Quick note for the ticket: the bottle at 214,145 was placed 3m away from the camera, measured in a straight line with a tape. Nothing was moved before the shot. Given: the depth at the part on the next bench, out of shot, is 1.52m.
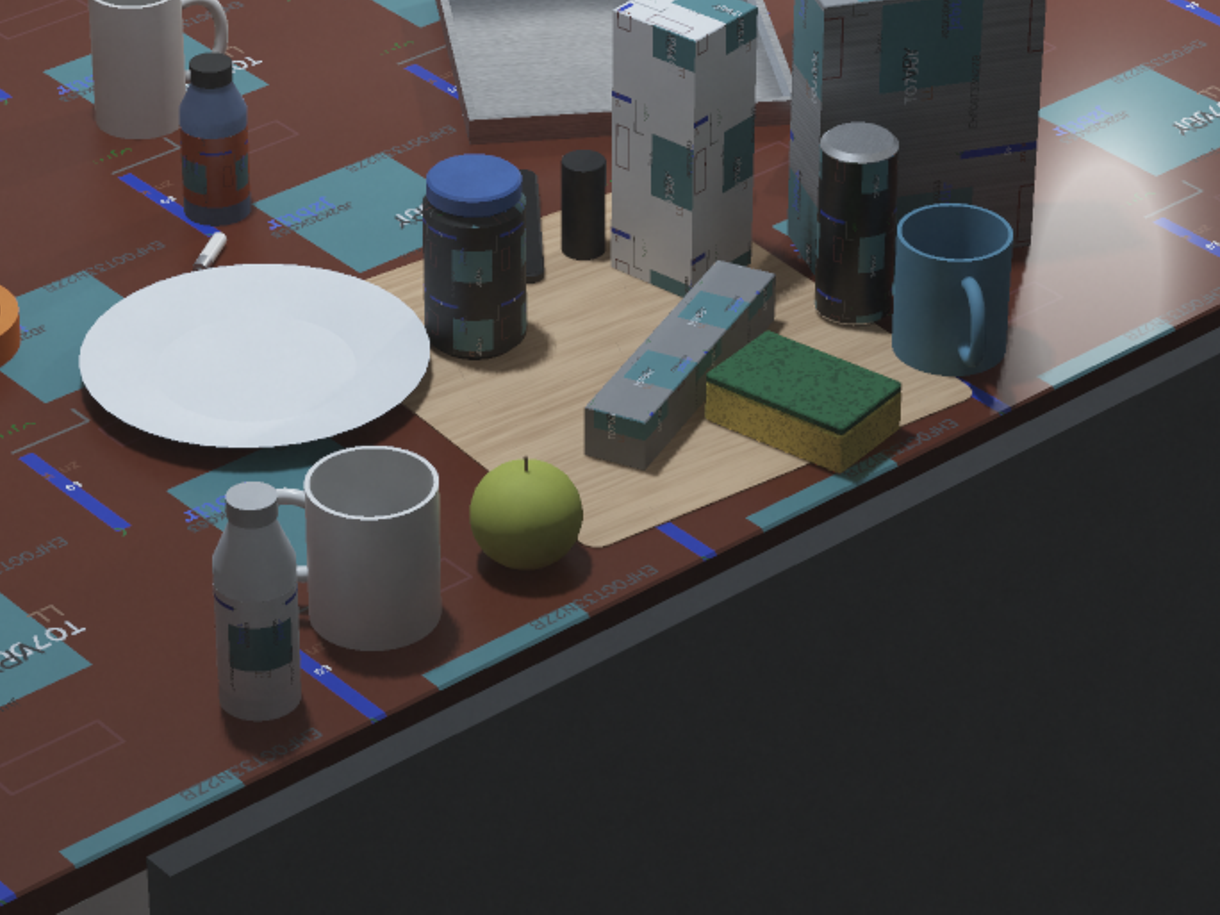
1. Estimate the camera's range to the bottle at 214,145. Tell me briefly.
The bottle at 214,145 sits 3m from the camera.
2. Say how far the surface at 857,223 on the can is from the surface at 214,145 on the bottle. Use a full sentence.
The vector from the surface at 857,223 on the can to the surface at 214,145 on the bottle has a length of 0.46m.
